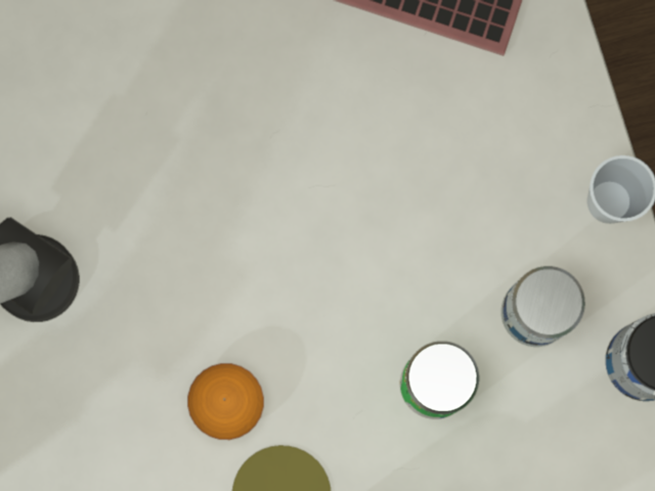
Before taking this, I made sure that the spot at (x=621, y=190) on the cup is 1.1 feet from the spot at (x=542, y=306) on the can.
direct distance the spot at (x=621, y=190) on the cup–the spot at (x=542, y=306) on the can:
1.1 feet
